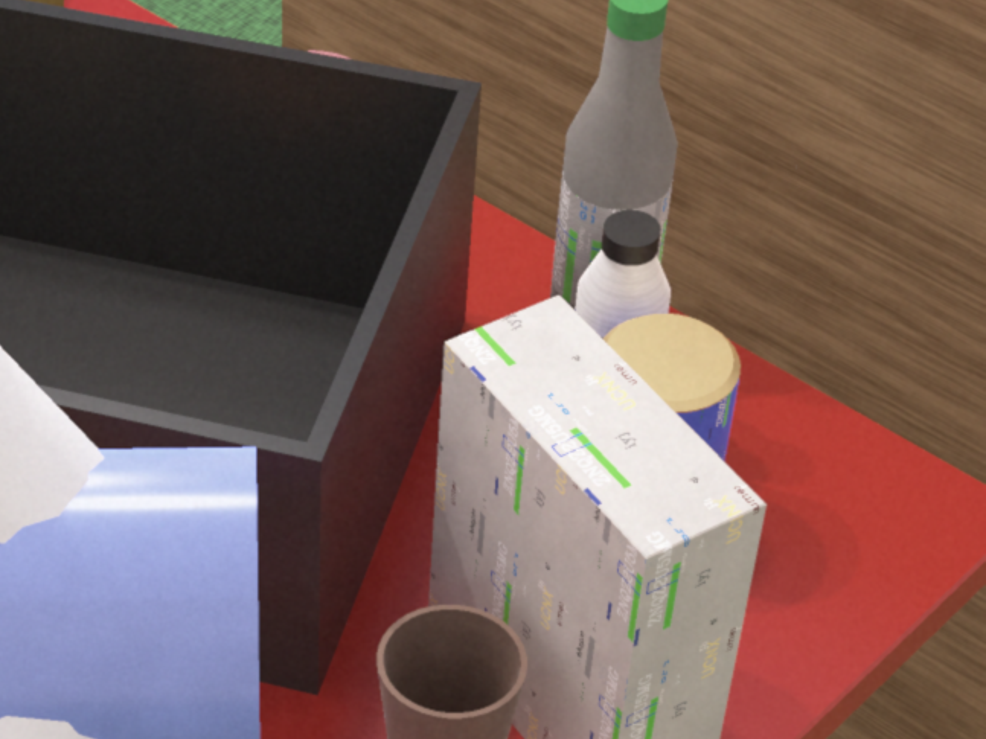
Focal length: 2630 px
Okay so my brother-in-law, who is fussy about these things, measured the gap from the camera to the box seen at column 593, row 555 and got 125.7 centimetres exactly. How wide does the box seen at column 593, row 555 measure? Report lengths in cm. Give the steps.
Distance from the camera = 125.7 cm (as stated)
Edges: (442, 378), (723, 715)
Span in the image = √((723 − 442)² + (715 − 378)²) = 439 px
Real span = distance from the camera × span in the image / focal length = 125.7 × 439 / 2630 = 21.0 cm
